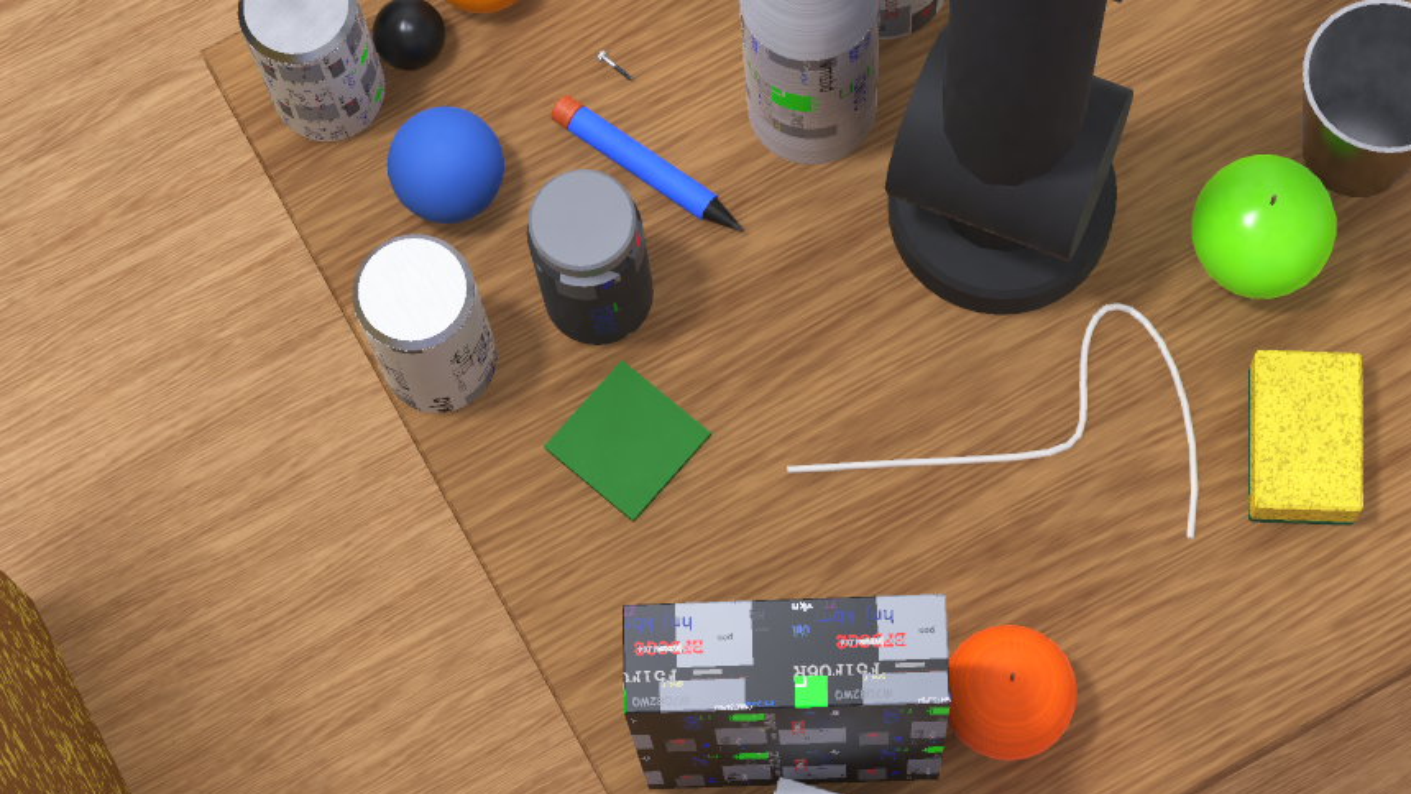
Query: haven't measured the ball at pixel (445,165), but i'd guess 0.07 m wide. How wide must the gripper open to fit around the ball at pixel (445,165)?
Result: 0.06 m.
